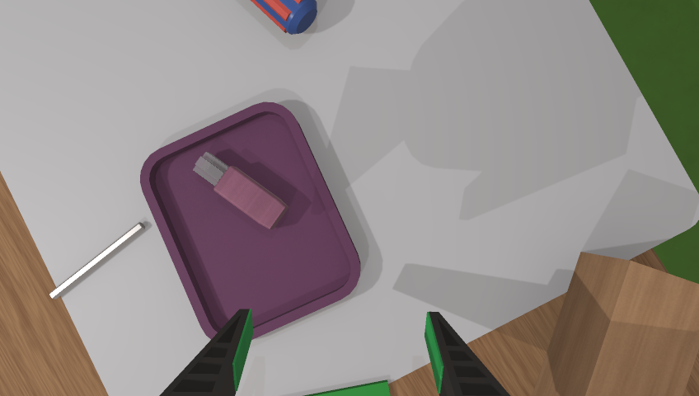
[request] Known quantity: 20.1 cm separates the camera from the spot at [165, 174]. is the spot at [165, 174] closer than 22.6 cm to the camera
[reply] Yes.
